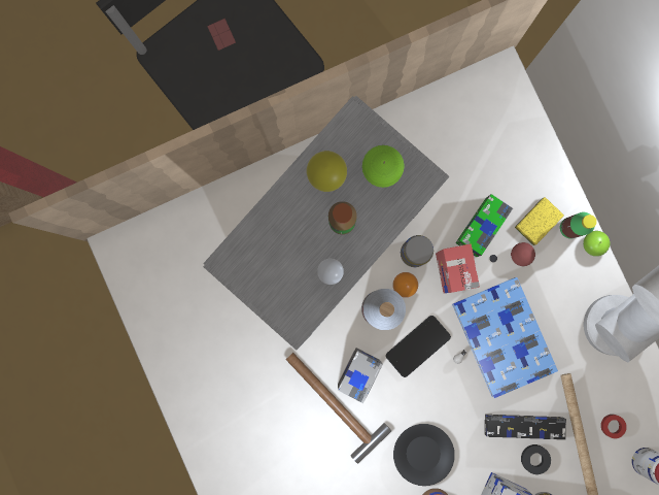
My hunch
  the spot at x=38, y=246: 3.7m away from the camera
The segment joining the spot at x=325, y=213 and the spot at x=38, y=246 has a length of 1.87m.
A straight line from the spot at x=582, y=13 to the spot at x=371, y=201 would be 0.94m long.
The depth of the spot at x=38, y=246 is 2.95m.
